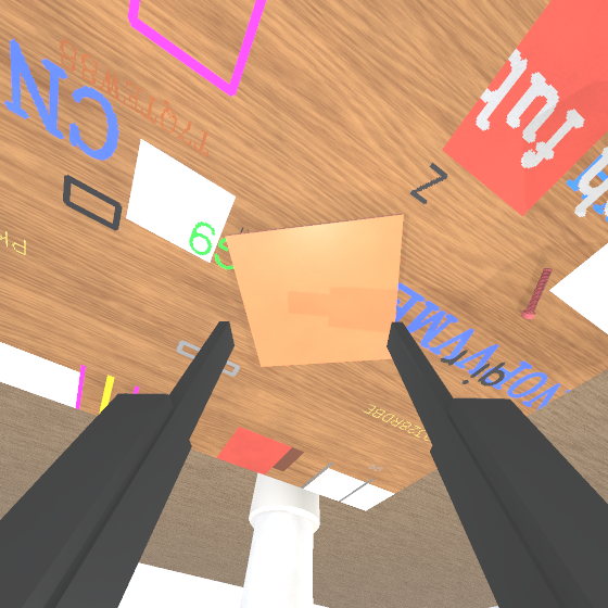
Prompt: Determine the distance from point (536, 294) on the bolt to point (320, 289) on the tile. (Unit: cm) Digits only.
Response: 13.6

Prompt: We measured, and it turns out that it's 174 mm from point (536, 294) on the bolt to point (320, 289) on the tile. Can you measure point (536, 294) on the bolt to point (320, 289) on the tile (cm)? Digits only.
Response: 17.4

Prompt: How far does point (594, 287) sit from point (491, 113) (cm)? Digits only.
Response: 16.5

